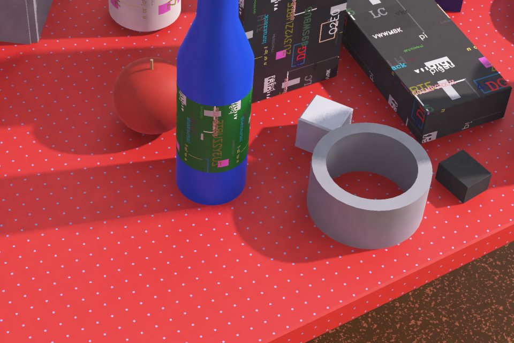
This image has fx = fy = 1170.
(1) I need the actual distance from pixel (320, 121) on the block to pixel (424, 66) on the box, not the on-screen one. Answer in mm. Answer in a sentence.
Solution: From pixel (320, 121) on the block to pixel (424, 66) on the box it is 123 millimetres.
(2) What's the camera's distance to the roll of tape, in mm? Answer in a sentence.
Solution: The distance between the lens and the roll of tape is 1002 millimetres.
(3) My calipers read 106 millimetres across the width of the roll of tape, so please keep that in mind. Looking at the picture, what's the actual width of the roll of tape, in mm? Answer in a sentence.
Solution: The width across the roll of tape works out to 106 millimetres.
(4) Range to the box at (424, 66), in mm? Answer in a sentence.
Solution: The z-distance from the camera to the box at (424, 66) is 1162 millimetres.
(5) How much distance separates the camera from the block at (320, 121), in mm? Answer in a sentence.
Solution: The camera depth at the block at (320, 121) is 1103 millimetres.
